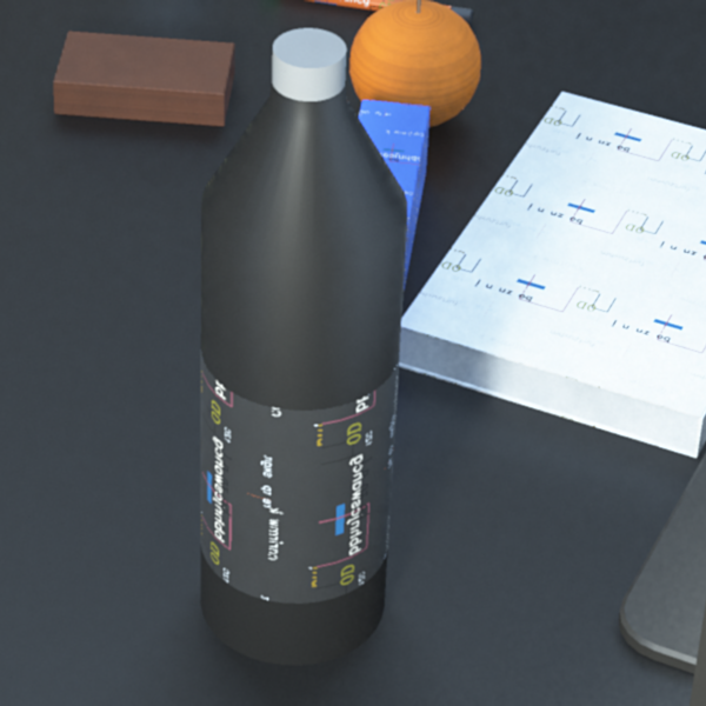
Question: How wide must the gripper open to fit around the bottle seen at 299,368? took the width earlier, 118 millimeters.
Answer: 118 millimeters

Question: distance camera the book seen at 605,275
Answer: approx. 2058 millimeters

